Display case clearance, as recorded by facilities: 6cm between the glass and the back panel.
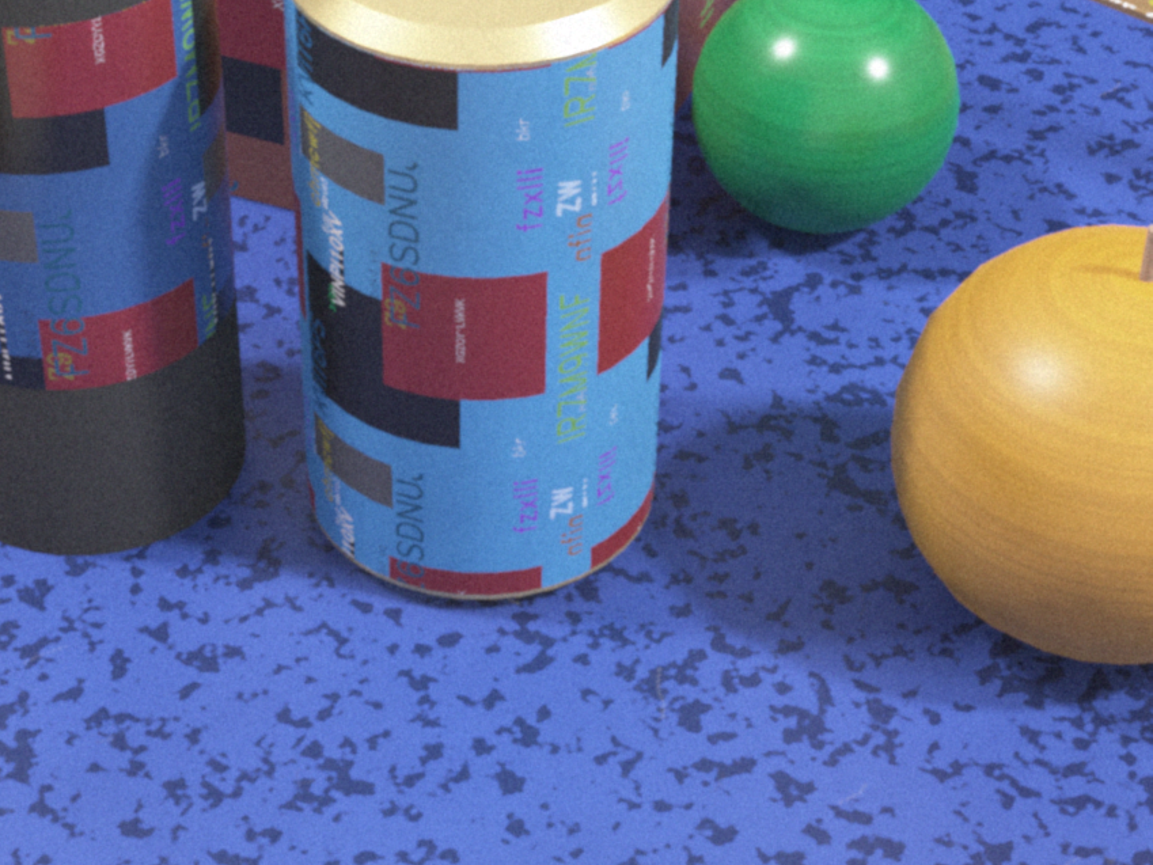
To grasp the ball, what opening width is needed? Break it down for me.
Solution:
Depth ≈ 57.4 cm
Edges: (731, 194), (920, 5)
Apparent size = √((920 - 731)² + (194 - 5)²) = 267 px
Focal length ≈ 2740 px
Real size = depth × apparent size / focal length = 57.4 × 267 / 2740 = 5.6 cm
